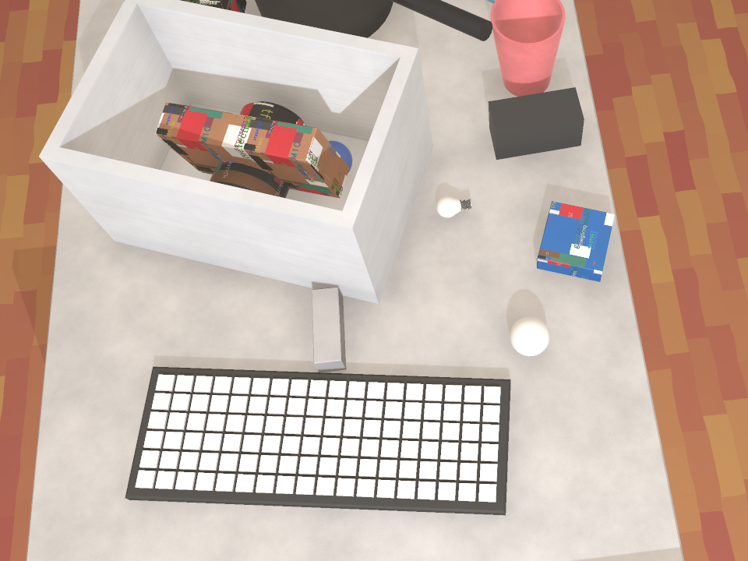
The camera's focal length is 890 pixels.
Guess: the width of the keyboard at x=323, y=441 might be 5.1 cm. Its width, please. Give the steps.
Depth: about 85.9 cm
Edge pixels: (315, 507), (320, 372)
Size in pixels = sqrt((320 - 315)^2 + (507 - 372)^2) = 135 px
True size = depth * size in pixels / focal length = 85.9 * 135 / 890 = 13.0 cm
